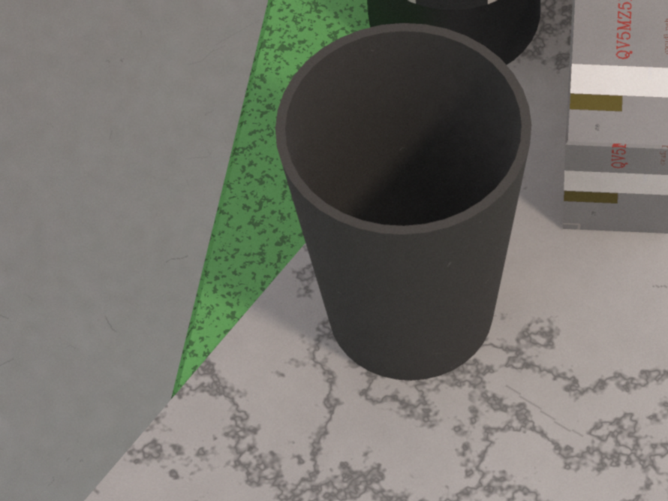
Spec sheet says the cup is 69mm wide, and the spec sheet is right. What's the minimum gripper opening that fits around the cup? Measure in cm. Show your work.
Actual span ≈ 6.9 cm (given)
So the width is 6.9 cm.
